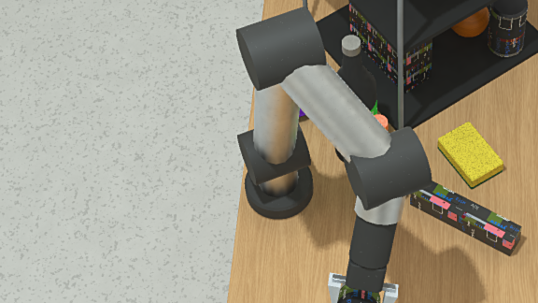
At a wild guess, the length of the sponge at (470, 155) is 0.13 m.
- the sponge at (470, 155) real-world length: 0.11 m
